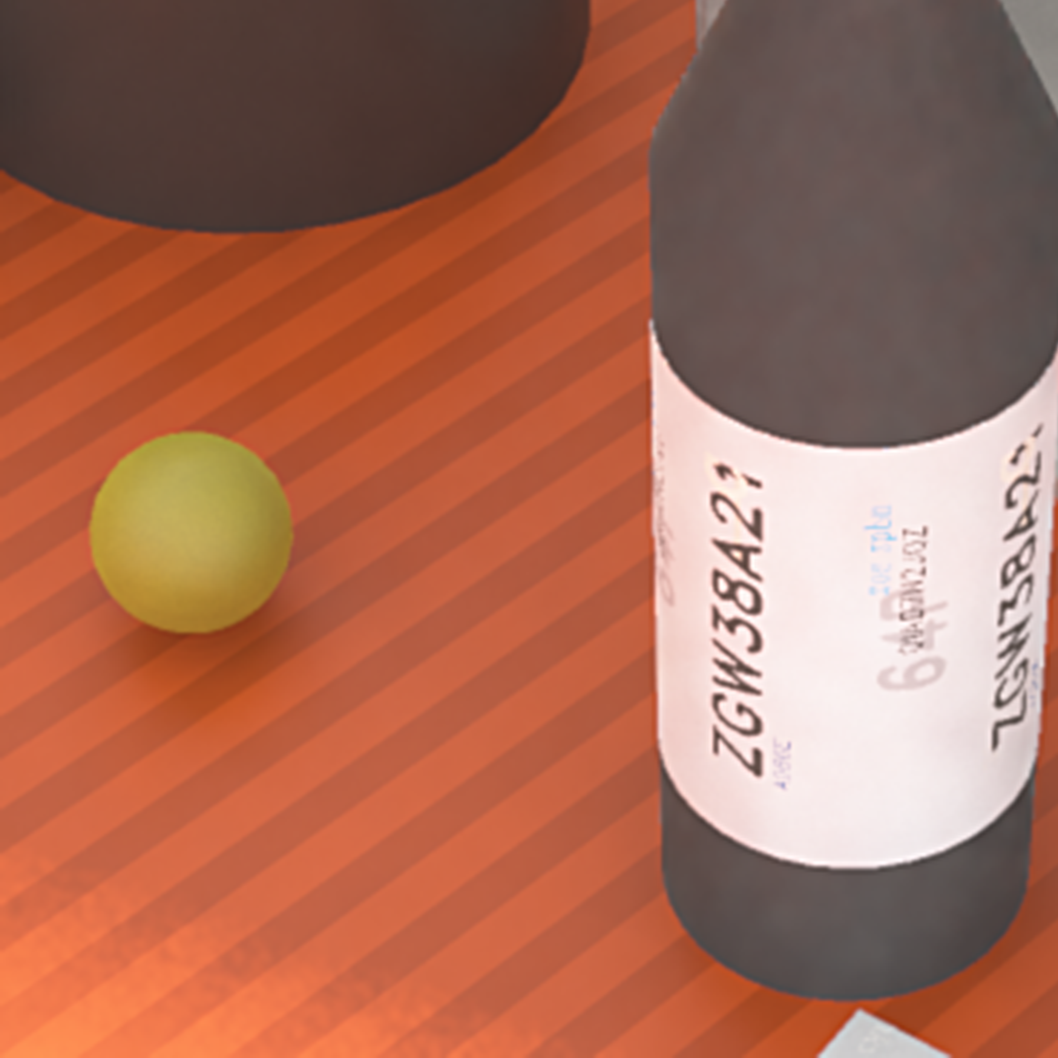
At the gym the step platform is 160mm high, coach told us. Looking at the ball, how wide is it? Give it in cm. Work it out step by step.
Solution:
Depth: about 95.4 cm
Endpoints: (120, 603), (261, 463)
Size in pixels = sqrt((261 - 120)^2 + (603 - 463)^2) = 199 px
Focal length: about 4510 px
Real size = depth * size in pixels / focal length = 95.4 * 199 / 4510 = 4.2 cm
